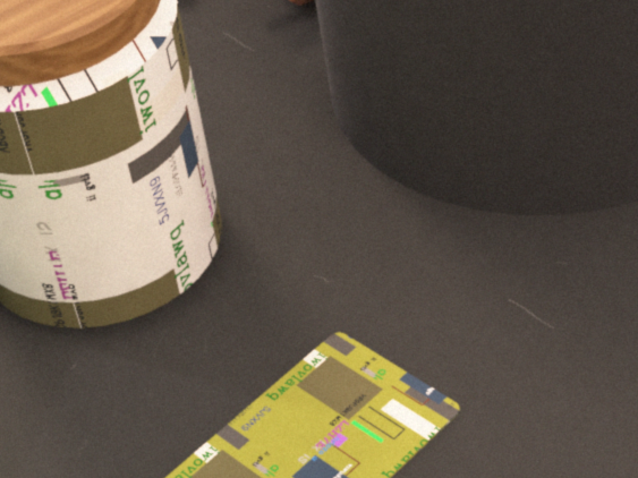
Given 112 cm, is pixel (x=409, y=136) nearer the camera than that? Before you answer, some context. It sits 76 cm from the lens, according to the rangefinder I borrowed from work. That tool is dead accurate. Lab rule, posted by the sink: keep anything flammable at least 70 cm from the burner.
Yes
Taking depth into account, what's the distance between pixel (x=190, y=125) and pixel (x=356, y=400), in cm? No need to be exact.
Between pixel (x=190, y=125) and pixel (x=356, y=400), the distance is 15 cm.
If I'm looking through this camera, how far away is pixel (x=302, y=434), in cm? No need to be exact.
The range from the camera to pixel (x=302, y=434) is 68 cm.
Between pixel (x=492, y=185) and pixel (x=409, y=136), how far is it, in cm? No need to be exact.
Pixel (x=409, y=136) and pixel (x=492, y=185) are 5 cm apart.
